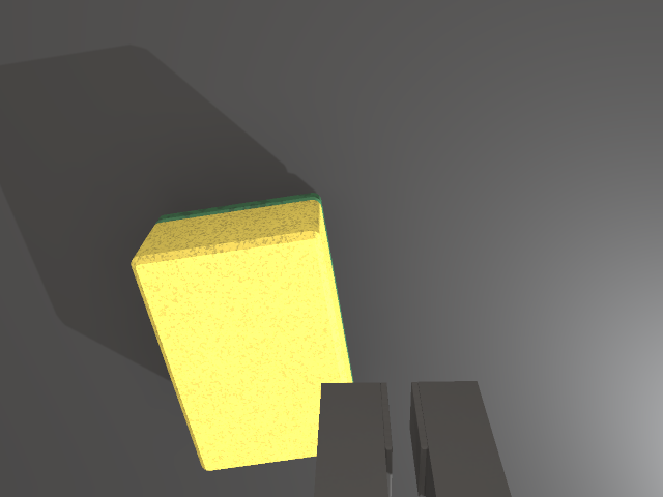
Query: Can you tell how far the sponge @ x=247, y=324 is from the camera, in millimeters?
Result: About 189 millimeters
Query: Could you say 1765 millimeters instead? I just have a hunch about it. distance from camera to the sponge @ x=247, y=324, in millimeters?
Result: About 189 millimeters
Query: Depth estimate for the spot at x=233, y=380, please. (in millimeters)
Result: About 199 millimeters
